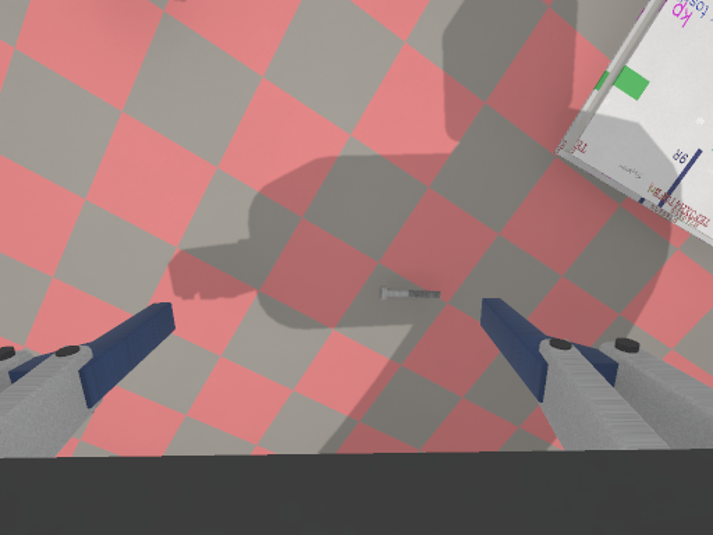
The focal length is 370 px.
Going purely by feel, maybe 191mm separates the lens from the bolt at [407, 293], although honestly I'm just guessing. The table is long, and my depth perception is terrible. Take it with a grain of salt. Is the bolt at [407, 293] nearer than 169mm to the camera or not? Yes.
